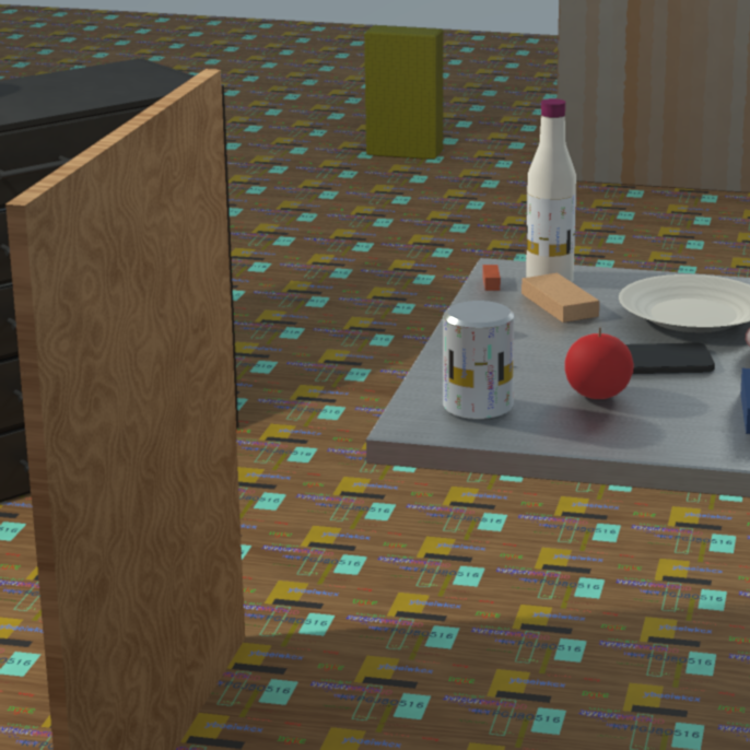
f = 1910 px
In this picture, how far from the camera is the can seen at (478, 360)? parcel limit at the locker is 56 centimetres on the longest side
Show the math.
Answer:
Physical size ≈ 7.2 cm
Opposite edges: (444, 360), (513, 360)
Apparent size = 513 - 444 = 69 px
Distance = focal length · physical size / apparent size = 1910 · 7.2 / 69 = 199.3 cm
